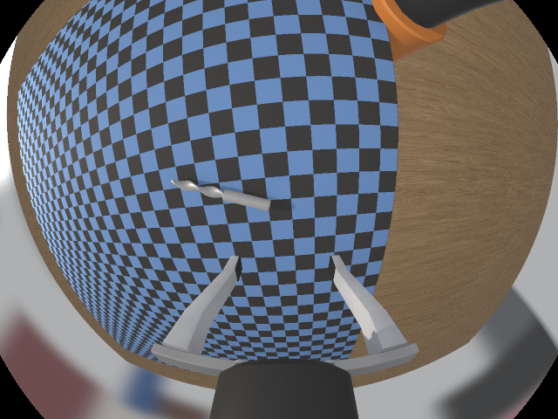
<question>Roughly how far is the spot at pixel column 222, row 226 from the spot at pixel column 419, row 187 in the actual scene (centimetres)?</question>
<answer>122.7cm</answer>
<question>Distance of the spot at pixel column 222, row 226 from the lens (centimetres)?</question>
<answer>20.6cm</answer>
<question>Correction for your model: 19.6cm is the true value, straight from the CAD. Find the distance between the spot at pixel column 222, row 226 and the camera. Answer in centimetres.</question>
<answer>19.6cm</answer>
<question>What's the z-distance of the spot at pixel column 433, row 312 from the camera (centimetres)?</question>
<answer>147.4cm</answer>
